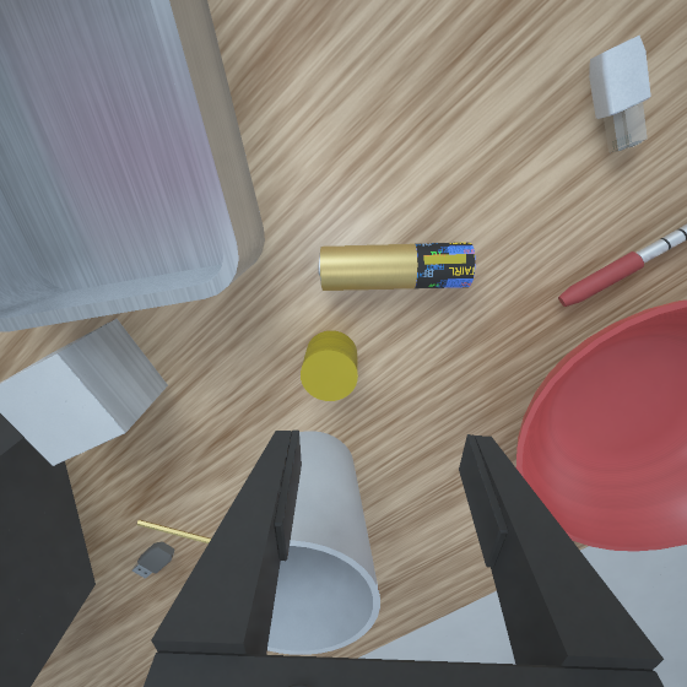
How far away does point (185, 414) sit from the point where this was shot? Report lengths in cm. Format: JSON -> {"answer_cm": 23.1}
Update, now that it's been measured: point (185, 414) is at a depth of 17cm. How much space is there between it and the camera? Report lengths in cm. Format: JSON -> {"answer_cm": 17}
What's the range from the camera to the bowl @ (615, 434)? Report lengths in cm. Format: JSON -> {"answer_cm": 16.5}
